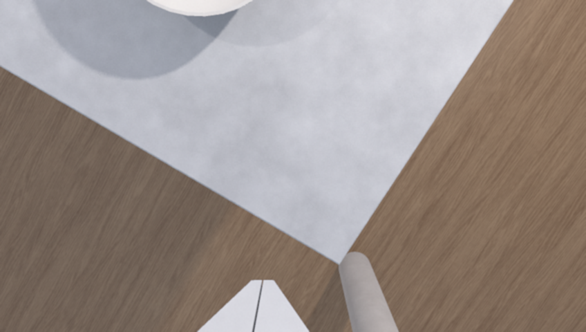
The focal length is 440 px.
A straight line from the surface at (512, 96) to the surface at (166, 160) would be 1011 mm long.
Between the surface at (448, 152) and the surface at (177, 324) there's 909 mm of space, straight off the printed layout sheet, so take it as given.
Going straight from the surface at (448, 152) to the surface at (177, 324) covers 909 mm.
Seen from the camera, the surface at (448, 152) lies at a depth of 1193 mm.
